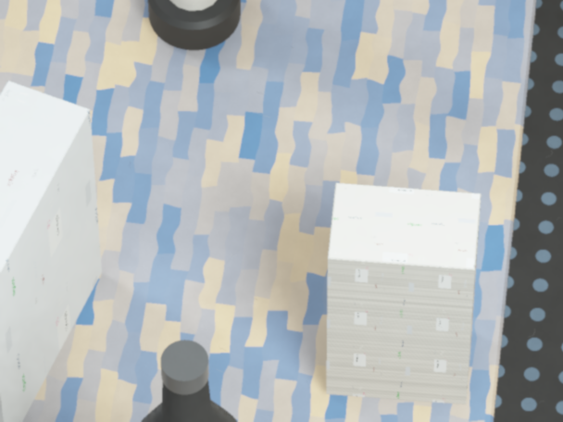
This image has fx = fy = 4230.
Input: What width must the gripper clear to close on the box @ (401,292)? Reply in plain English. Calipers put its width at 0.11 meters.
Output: 0.11 meters
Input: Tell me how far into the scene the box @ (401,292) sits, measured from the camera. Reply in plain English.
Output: The camera is 3.2 meters from the box @ (401,292).
